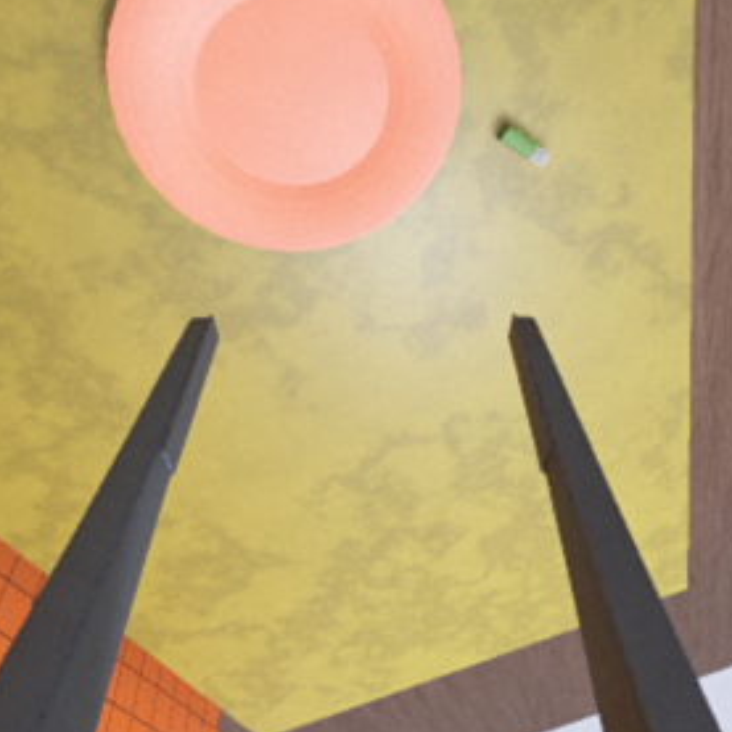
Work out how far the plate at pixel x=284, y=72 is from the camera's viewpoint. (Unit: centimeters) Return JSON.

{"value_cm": 31.2}

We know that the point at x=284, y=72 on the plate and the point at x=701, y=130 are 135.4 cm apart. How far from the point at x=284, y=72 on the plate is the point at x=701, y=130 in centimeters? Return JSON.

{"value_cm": 135.4}

